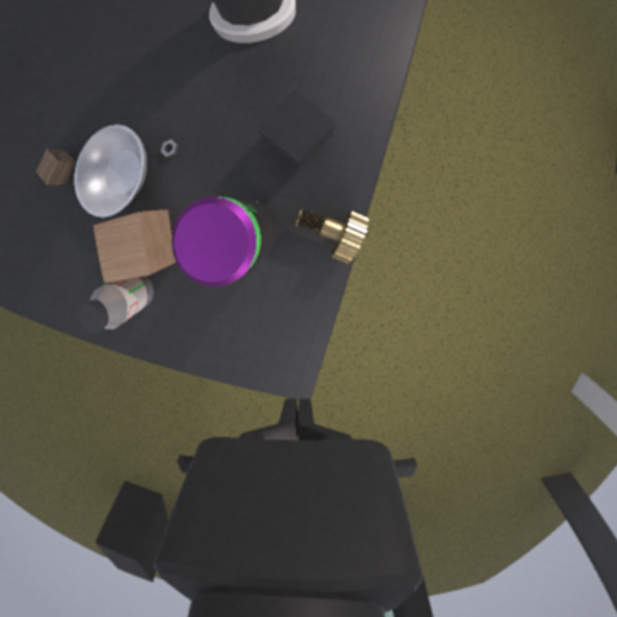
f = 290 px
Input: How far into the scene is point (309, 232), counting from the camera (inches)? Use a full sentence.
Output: Point (309, 232) sits 11.1 in from the camera.
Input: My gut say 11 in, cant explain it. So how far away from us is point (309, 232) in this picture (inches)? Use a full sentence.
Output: Along the camera's viewing axis, point (309, 232) is 11.1 in out.
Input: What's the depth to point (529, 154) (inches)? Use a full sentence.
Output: Point (529, 154) is at a depth of 31.4 in.
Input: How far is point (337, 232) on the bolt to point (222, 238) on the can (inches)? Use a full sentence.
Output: The direct distance between point (337, 232) on the bolt and point (222, 238) on the can works out to 4.9 in.
